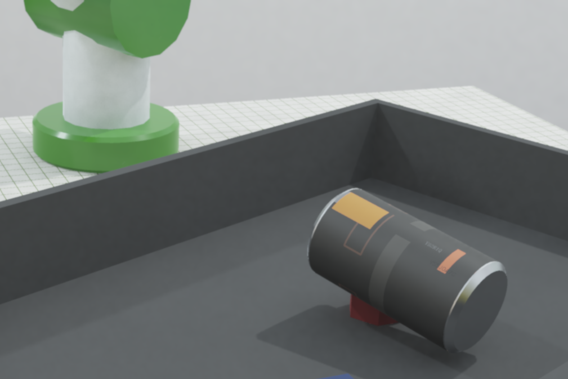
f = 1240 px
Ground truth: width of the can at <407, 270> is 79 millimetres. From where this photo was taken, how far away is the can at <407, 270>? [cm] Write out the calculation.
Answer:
Physical size = 7.9 cm (as stated)
Edges: (382, 312), (429, 225)
Apparent size = √((429 - 382)² + (312 - 225)²) = 99 px
Distance from the camera = focal length · physical size / apparent size = 1240 · 7.9 / 99 = 98.9 cm
